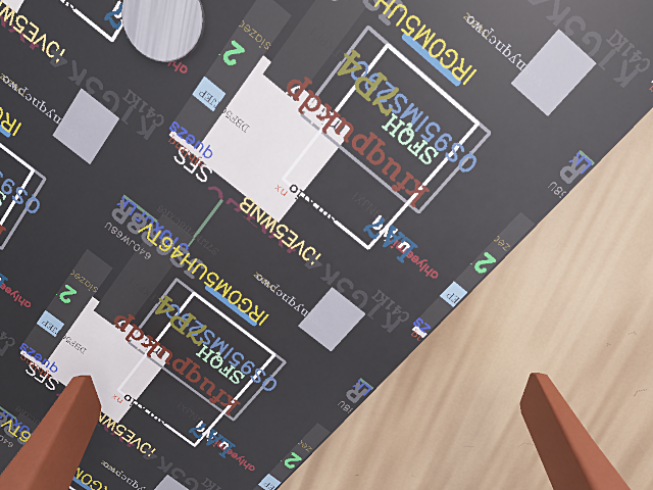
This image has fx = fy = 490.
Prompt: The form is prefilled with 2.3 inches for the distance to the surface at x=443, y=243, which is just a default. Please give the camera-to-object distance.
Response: Roughly 4.6 inches

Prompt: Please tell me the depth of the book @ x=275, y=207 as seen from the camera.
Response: Roughly 4.6 inches

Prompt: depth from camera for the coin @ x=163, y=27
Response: Roughly 4.2 inches

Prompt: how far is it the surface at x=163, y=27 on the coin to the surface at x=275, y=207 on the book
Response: Roughly 1.8 inches

